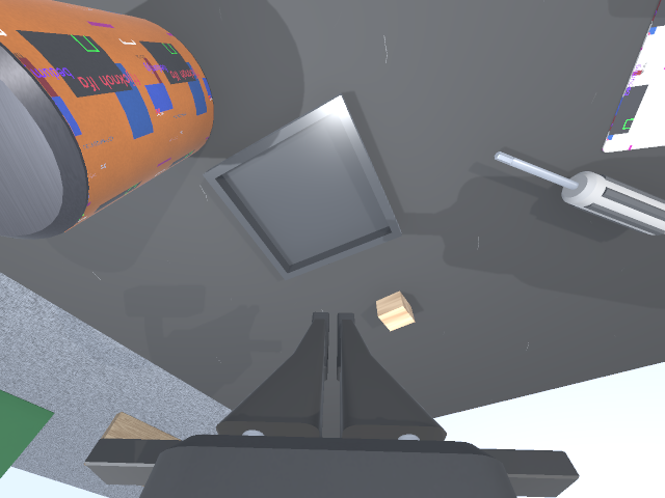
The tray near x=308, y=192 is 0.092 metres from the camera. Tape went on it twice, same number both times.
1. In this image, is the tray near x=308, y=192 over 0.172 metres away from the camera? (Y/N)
N
